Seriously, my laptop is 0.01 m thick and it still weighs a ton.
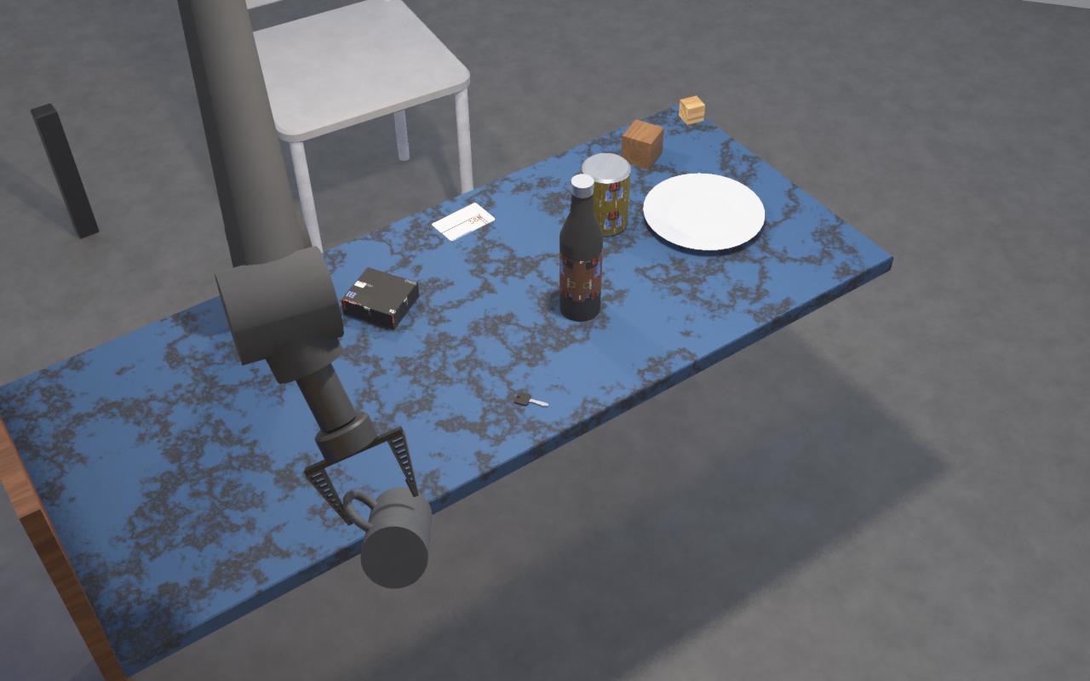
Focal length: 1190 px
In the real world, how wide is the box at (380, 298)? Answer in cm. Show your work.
Depth ~ 171.6 cm
Edges: (350, 288), (410, 307)
Size in the image = sqrt((410 - 350)**2 + (307 - 288)**2) = 63 px
Real size = depth * size in the image / focal length = 171.6 * 63 / 1190 = 9.1 cm
